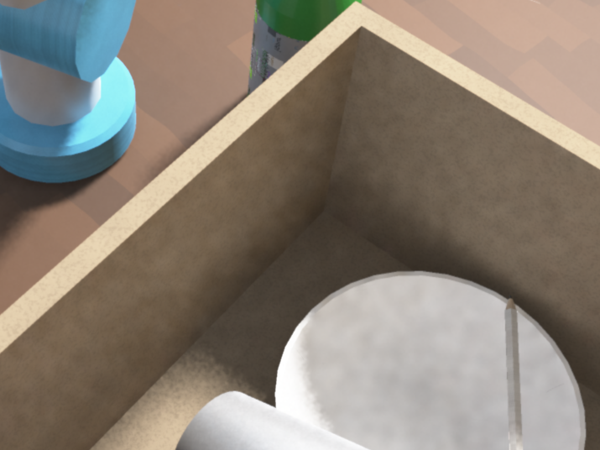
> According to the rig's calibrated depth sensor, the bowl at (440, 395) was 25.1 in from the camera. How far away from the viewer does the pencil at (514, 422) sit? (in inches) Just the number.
22.5
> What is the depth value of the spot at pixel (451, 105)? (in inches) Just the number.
22.6
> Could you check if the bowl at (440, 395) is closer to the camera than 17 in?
No
